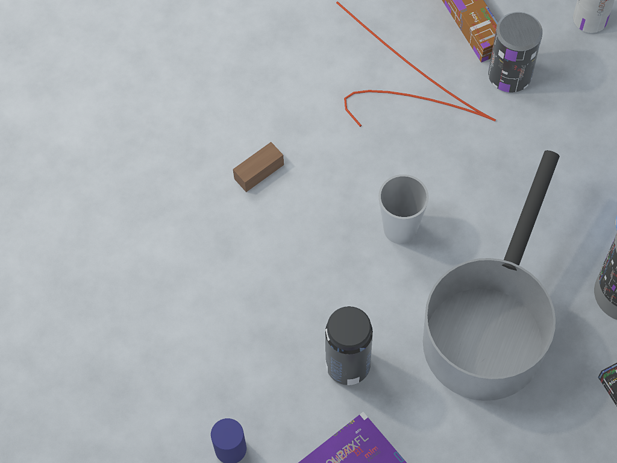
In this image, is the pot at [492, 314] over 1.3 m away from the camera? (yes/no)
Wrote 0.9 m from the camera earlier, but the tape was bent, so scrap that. Yes.
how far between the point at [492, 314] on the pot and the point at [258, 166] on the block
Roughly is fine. ~0.4 m
